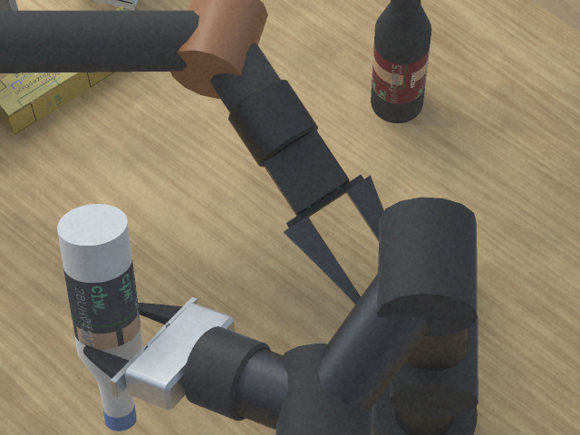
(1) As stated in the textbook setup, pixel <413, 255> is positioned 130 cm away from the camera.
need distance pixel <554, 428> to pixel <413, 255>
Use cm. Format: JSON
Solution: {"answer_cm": 46.2}
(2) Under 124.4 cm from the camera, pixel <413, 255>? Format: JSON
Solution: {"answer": false}
